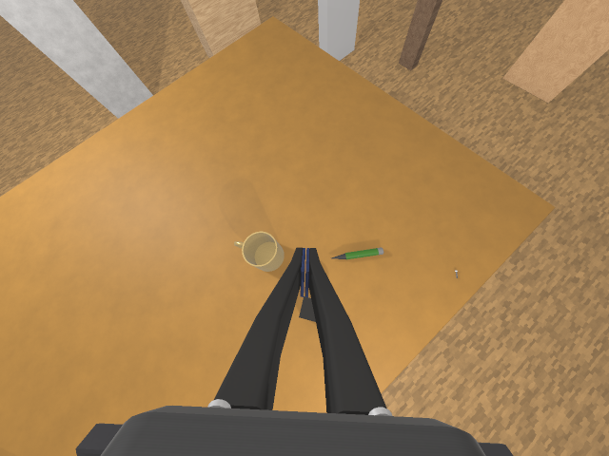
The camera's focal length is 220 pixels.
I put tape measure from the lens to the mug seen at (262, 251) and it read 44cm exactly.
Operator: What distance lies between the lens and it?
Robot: 44cm
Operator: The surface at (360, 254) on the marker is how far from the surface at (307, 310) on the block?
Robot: 13.9cm
